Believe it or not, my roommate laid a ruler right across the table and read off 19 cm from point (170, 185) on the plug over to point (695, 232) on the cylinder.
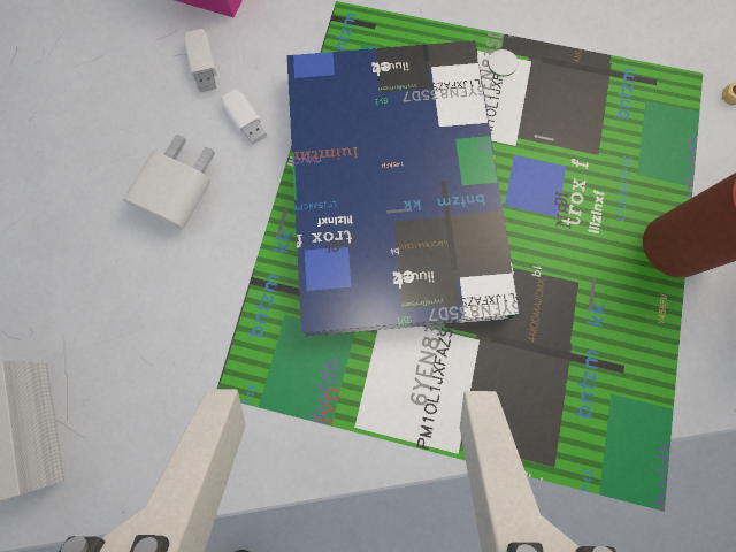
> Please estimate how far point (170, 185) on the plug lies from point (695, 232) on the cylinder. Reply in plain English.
The distance from point (170, 185) on the plug to point (695, 232) on the cylinder is 19 cm.
